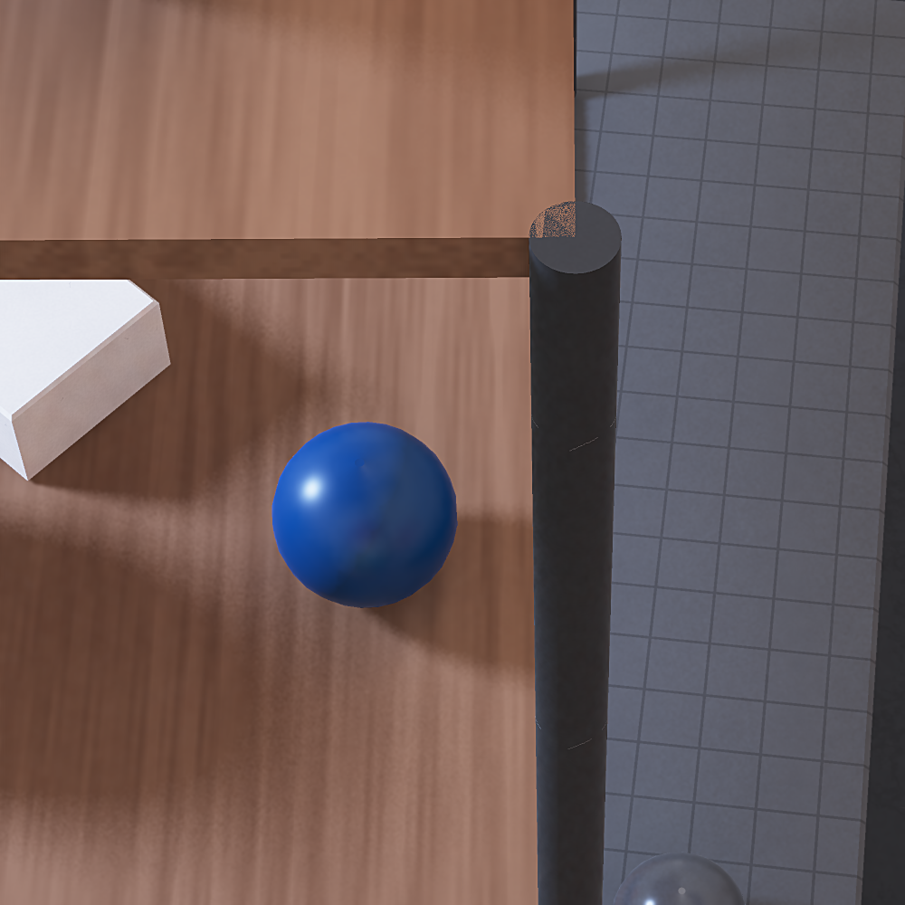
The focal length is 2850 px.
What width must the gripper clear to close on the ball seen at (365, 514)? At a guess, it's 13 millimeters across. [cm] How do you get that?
Depth: about 65.0 cm
Opposite edges: (272, 514), (456, 514)
Span in the image = 456 - 272 = 184 px
Actual span = depth * span in the image / focal length = 65.0 * 184 / 2850 = 4.2 cm
